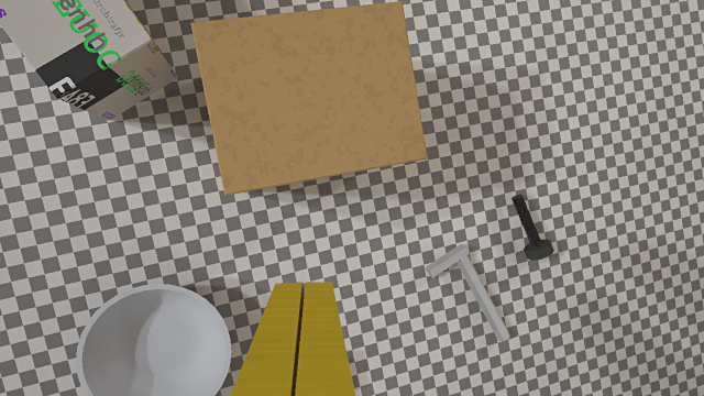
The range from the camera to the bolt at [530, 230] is 32.7 centimeters.
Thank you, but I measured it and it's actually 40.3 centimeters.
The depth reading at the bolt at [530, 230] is 40.3 centimeters.
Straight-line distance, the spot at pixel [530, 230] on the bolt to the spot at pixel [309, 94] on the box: 24.9 centimeters.
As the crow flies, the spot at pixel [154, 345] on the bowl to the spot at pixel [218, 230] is 9.7 centimeters.
